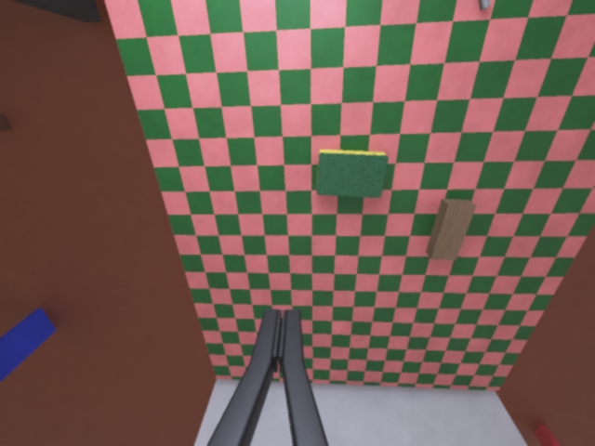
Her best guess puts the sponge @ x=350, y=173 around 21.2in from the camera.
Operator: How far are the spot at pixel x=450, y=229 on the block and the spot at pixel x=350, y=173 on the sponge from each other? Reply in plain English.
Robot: Looks like 7.8in.
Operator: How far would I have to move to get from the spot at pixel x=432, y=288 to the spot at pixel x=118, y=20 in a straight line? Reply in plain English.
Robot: approx 26.4in
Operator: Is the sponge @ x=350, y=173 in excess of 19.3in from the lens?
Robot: No.
